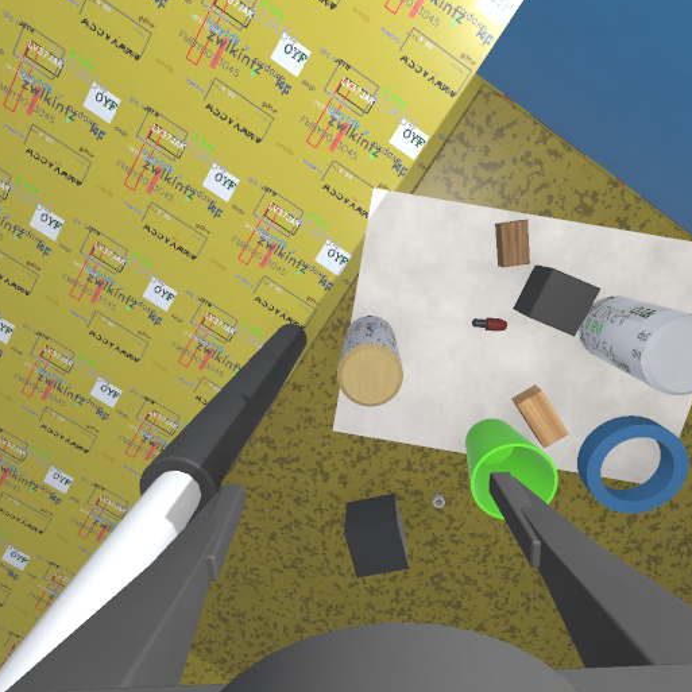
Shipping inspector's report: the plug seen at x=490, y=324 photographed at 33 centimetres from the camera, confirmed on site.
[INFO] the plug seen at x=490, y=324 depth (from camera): 33 centimetres.
